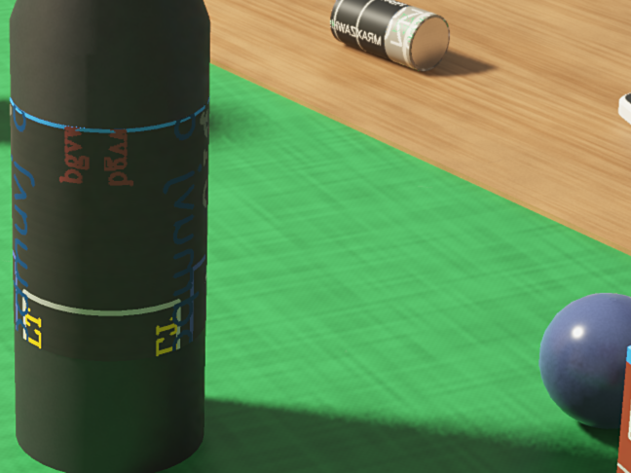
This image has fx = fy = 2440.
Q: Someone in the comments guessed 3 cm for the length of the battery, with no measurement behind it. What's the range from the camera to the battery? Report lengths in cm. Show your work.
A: Real span ≈ 5.5 cm
Edges: (332, 10), (447, 49)
Apparent span = √((447 - 332)² + (49 - 10)²) = 121 px
Depth = focal length · real span / apparent span = 2440 · 5.5 / 121 = 110.9 cm
